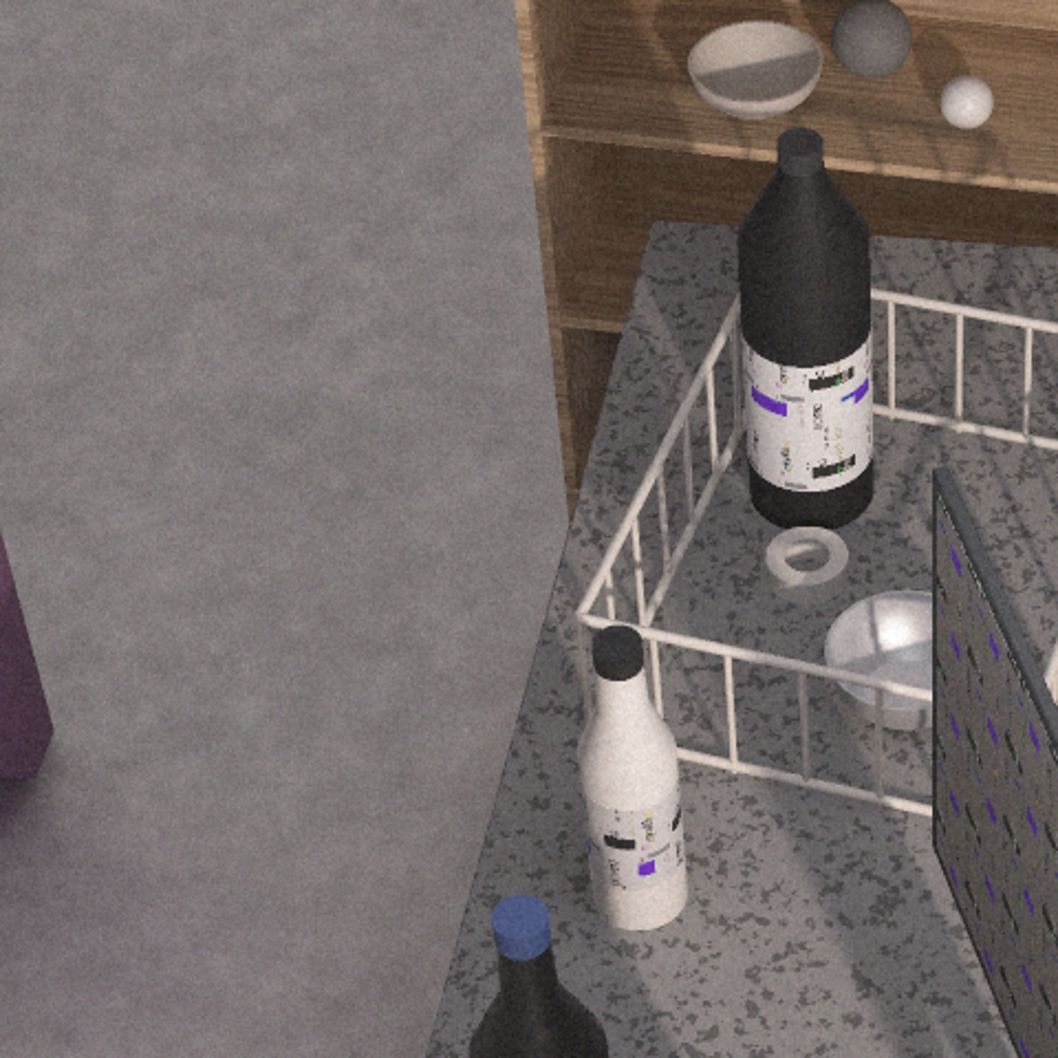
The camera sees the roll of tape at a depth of 2.35 m.
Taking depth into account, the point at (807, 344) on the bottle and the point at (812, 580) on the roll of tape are 0.17 m apart.
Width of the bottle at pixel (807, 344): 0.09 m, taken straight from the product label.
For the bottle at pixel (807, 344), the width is 0.09 m.
